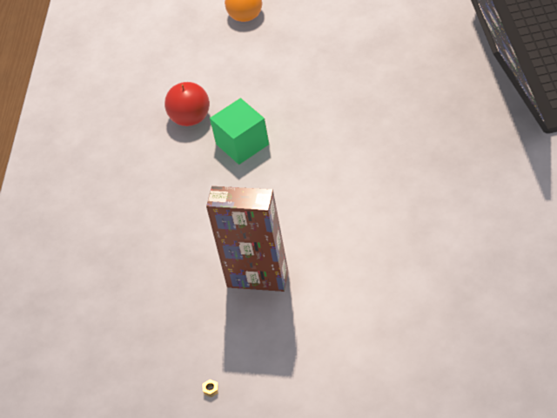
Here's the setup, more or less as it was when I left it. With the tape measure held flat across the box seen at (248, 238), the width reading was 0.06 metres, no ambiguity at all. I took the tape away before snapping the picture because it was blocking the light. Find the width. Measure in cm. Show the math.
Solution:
Physical size = 6.0 cm (given)
So the width is 6.0 cm.
